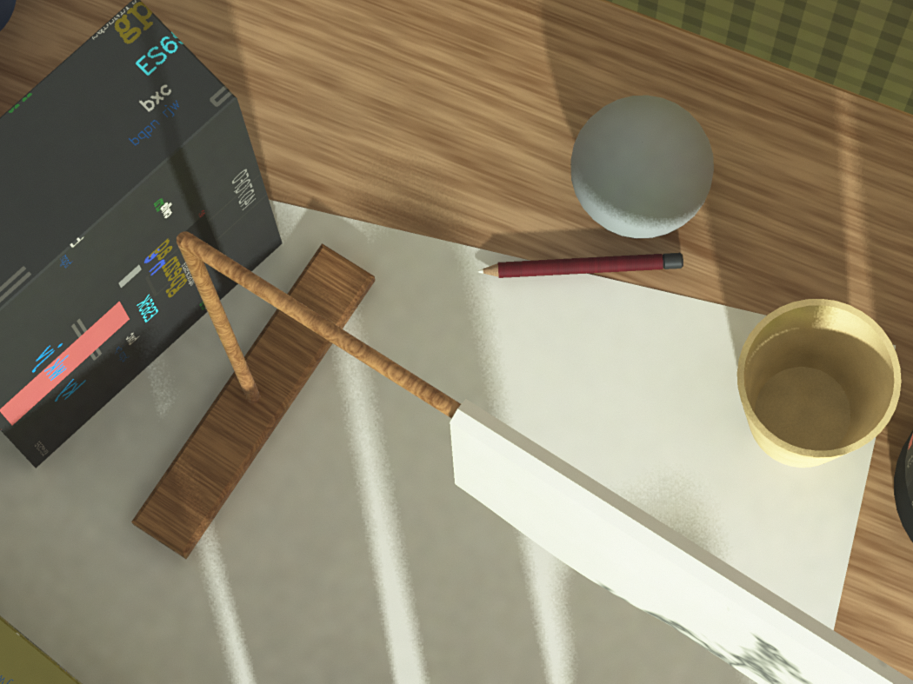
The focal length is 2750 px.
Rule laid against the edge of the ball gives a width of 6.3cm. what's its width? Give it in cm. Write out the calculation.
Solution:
Physical size = 6.3 cm (your figure)
There's nothing to calculate: the width is 6.3 cm.
